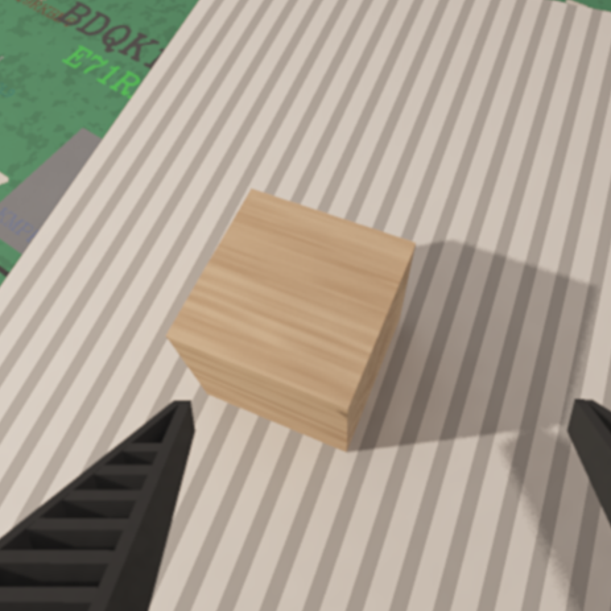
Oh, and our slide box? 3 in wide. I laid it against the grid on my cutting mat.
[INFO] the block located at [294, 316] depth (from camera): 6 in
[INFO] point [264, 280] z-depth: 6 in
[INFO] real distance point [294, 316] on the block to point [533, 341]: 4 in
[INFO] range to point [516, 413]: 7 in
